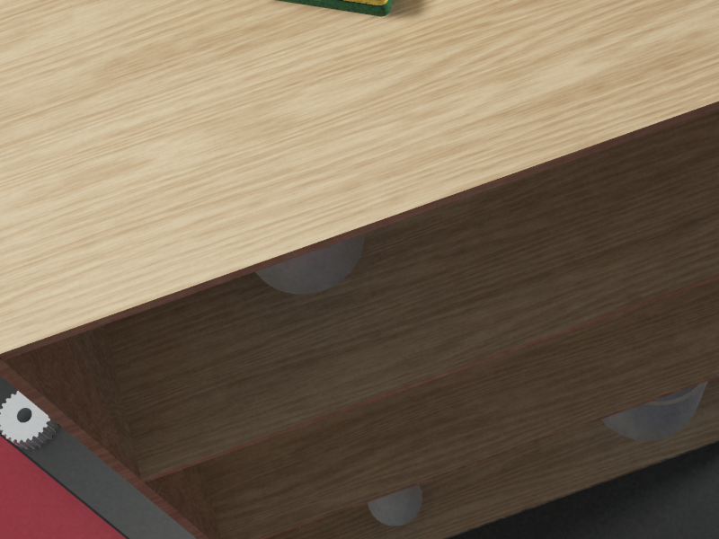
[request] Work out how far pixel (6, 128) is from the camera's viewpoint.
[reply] 0.464 metres
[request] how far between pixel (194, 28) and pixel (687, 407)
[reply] 0.528 metres
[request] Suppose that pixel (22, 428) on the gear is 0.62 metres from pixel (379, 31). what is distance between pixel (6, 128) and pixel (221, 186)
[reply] 0.096 metres
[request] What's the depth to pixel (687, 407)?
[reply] 0.844 metres
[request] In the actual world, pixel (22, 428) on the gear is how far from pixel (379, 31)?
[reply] 0.62 metres
